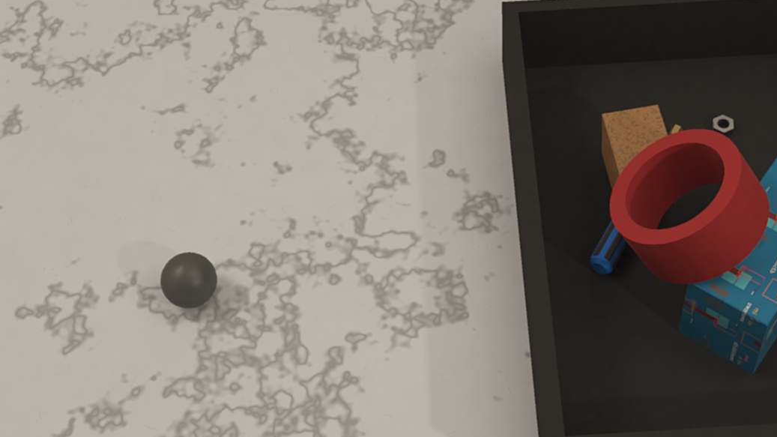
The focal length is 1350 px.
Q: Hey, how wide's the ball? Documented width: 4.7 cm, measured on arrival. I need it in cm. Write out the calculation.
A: True span = 4.7 cm (given)
Answer: 4.7 cm
